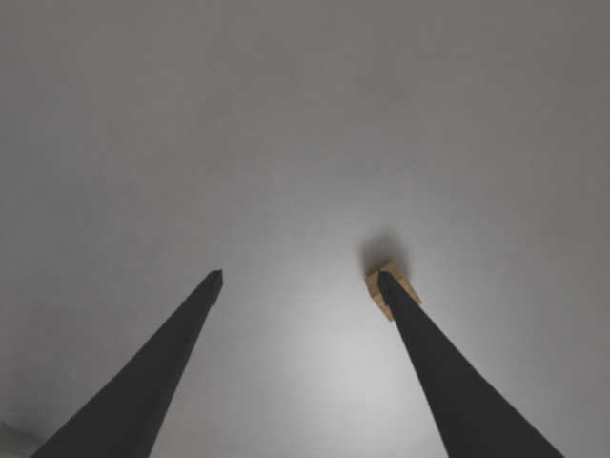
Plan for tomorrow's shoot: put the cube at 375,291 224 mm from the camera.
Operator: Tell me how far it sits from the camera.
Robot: The depth is 304 mm.
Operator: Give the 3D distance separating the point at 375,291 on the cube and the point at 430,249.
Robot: 71 mm or so.
